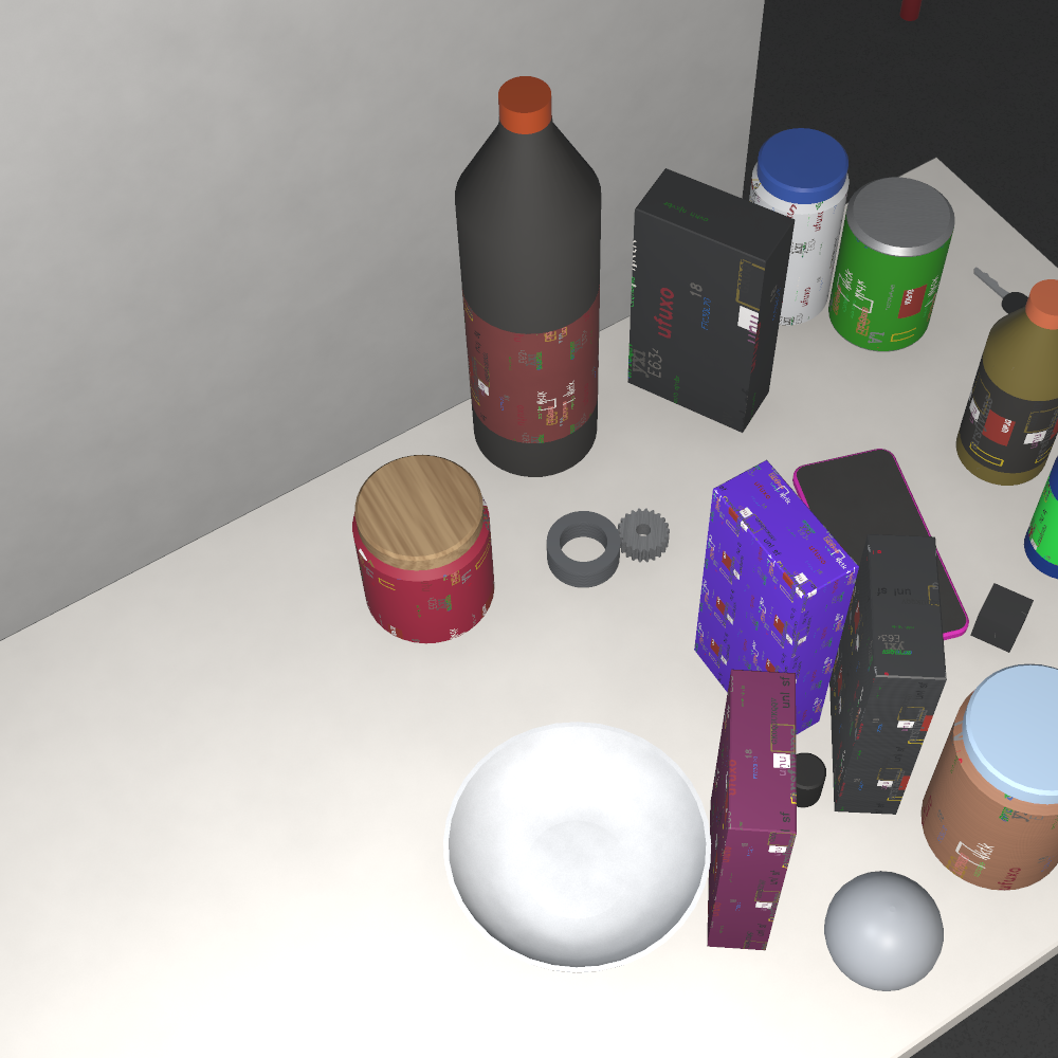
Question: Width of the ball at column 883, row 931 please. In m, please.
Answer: Maybe 0.065 meters.

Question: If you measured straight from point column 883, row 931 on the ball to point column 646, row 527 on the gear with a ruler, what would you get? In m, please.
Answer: roughly 0.331 meters

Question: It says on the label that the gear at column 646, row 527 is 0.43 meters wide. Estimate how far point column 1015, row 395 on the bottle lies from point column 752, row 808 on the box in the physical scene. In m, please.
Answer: It's about 0.384 meters.

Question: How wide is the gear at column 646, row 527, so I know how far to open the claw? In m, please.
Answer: Roughly 0.034 meters. The 0.43 meters figure must have the wrong number or unit.

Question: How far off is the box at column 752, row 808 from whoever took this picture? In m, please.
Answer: That's 0.877 meters.

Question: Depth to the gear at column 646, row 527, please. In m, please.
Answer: Depth: 1.167 meters.

